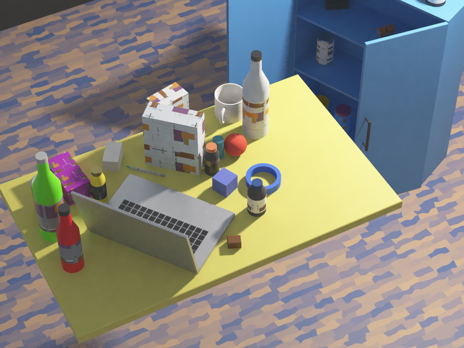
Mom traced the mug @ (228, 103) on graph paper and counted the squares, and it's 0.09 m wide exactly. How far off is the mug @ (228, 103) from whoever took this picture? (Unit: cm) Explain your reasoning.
Real span = 9.0 cm (given)
Edges: (214, 103), (242, 103)
Span in the image = 242 - 214 = 28 px
Focal length ≈ 1200 px
Distance = focal length * real span / span in the image = 1200 * 9.0 / 28 = 385.7 cm
